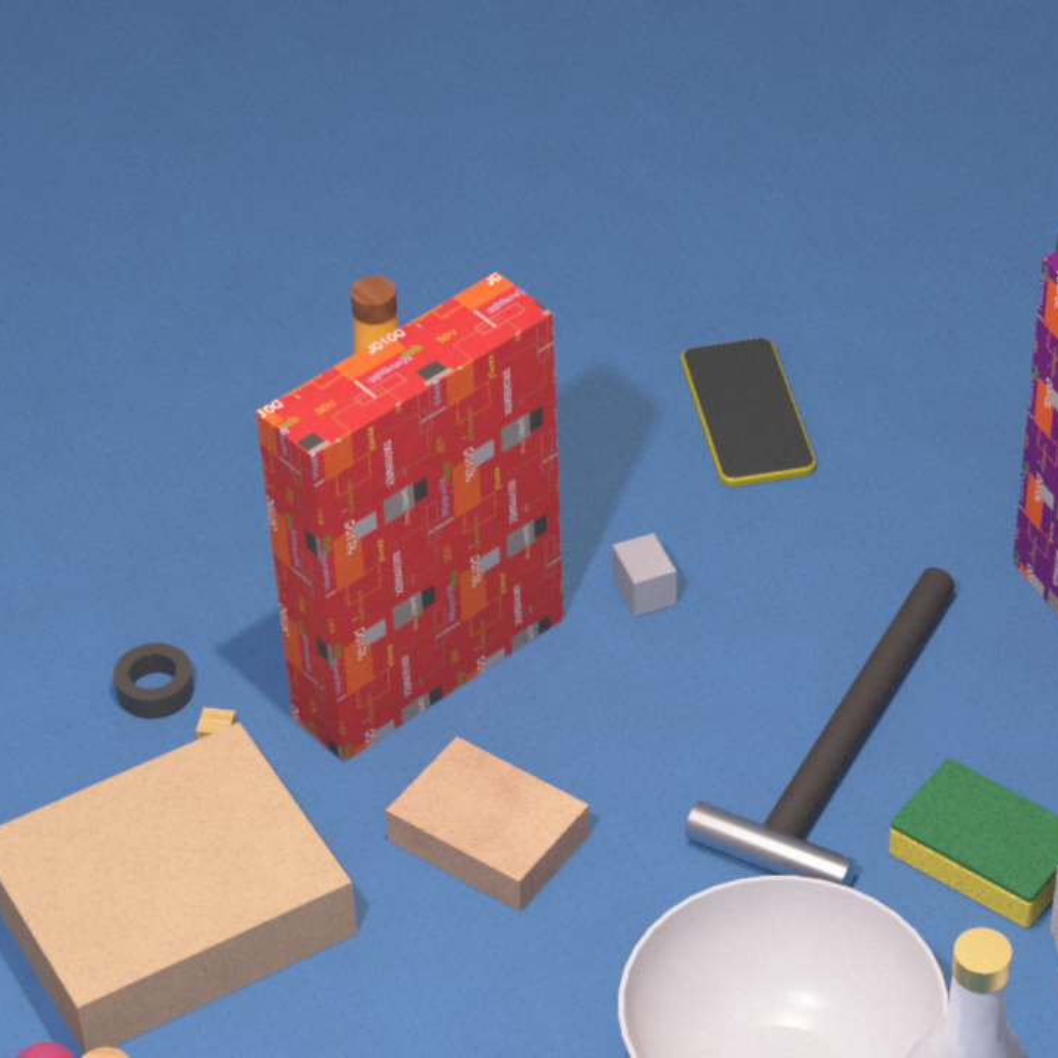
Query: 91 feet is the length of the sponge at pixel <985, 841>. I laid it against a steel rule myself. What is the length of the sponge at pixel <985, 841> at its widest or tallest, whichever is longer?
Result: 91 feet can't be right. It looks like about 0.4 feet.
